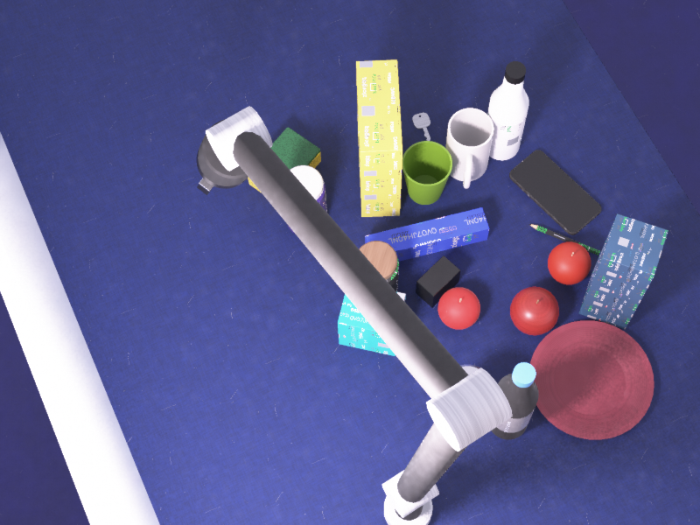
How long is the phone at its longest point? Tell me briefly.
Approximately 0.15 meters.
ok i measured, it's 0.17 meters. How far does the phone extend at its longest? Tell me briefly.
0.17 meters.
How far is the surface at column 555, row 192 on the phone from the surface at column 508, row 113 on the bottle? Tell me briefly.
0.2 meters
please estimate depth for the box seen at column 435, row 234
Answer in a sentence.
That's 2.24 meters.
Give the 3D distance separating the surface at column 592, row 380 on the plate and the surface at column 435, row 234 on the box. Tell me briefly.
Straight line: 0.37 meters.
